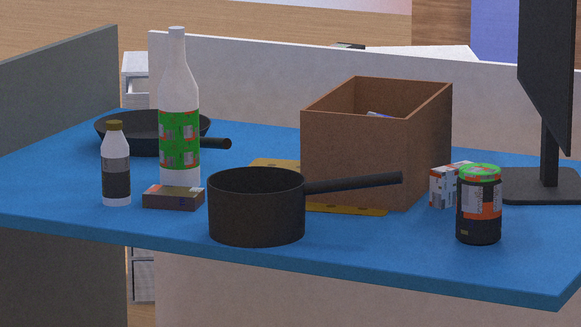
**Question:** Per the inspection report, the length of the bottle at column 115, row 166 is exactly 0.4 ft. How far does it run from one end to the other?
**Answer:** 0.4 ft.

